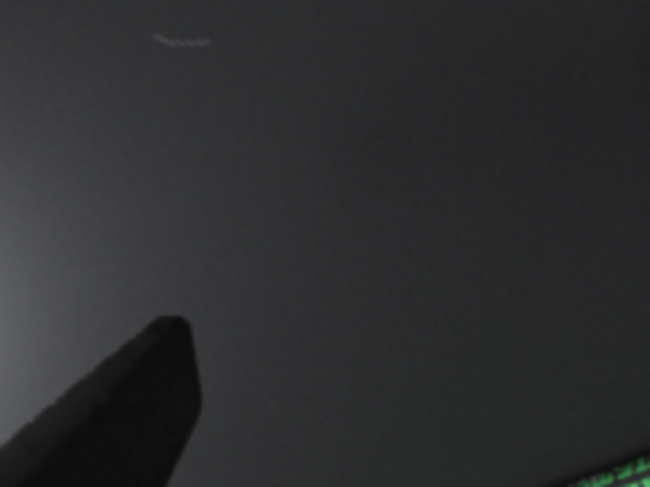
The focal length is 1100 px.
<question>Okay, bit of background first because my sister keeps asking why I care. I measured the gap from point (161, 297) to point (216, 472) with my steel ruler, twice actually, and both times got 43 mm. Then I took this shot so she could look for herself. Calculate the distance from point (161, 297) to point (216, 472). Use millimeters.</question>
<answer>43 mm</answer>
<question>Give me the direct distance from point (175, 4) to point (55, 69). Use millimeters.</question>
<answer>29 mm</answer>
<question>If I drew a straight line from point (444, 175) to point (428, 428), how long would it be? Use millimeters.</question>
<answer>59 mm</answer>
